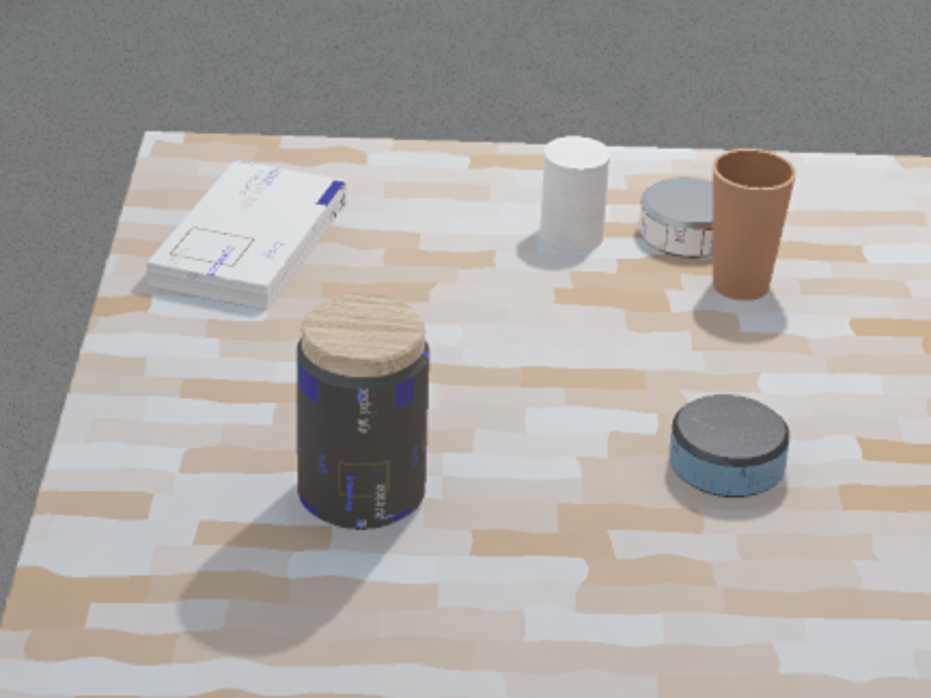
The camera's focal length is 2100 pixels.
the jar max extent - 0.16 meters
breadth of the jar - 0.09 meters
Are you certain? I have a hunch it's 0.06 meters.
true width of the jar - 0.09 meters
